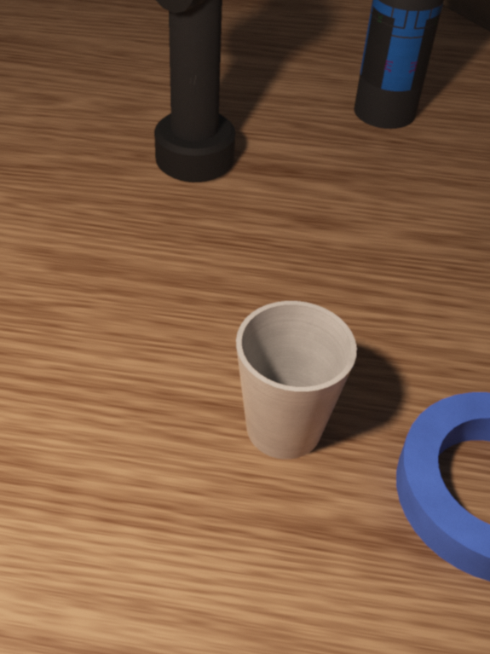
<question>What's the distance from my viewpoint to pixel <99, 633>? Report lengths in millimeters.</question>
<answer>408 mm.</answer>
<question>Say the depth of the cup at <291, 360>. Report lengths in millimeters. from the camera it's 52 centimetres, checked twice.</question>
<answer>520 mm.</answer>
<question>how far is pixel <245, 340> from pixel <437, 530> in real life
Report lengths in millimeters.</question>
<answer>158 mm.</answer>
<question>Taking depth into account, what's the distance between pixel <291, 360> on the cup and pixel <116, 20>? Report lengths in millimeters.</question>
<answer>582 mm.</answer>
